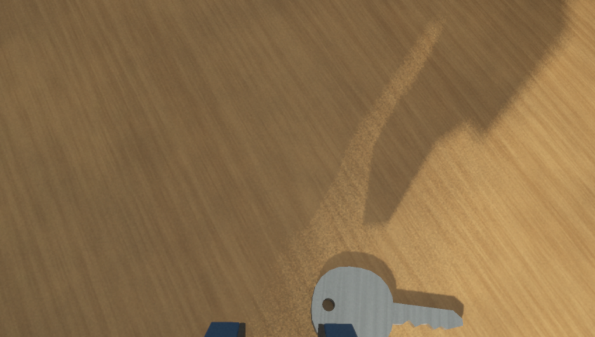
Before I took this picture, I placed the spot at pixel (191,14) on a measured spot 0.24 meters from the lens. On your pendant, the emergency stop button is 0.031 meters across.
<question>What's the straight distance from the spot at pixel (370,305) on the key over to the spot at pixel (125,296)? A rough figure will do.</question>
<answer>Approximately 0.09 meters</answer>
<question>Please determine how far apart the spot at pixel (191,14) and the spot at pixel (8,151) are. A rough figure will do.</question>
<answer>Approximately 0.11 meters</answer>
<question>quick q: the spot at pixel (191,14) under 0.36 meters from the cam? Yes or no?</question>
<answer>Yes</answer>
